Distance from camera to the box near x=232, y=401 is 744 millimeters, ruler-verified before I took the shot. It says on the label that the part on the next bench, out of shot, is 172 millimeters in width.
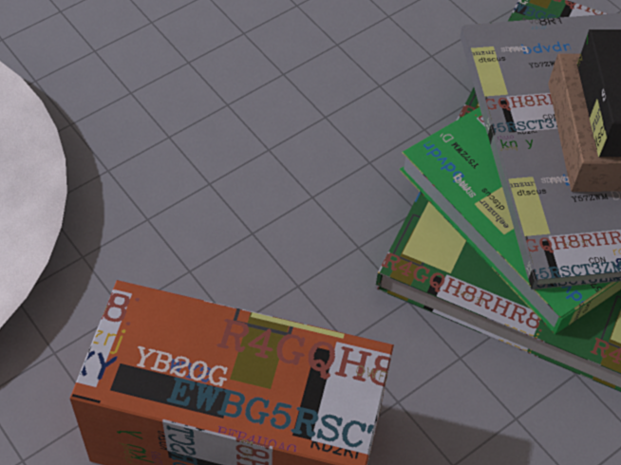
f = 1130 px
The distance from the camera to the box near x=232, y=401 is 744 millimeters.
